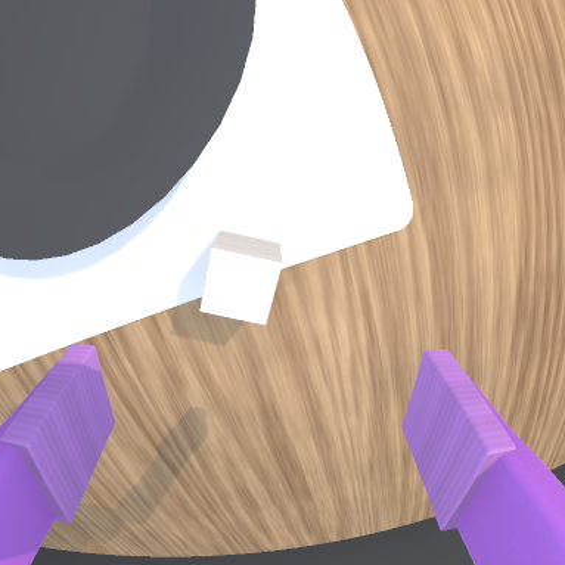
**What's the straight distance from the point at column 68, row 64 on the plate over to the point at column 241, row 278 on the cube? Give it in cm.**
14.5 centimetres.

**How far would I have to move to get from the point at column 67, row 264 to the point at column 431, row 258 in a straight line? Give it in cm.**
21.2 centimetres.

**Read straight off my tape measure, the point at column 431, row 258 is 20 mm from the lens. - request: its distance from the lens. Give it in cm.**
20 mm can't be right. It looks like about 20 centimetres.

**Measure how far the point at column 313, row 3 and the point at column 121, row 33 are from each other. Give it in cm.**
9.5 centimetres.

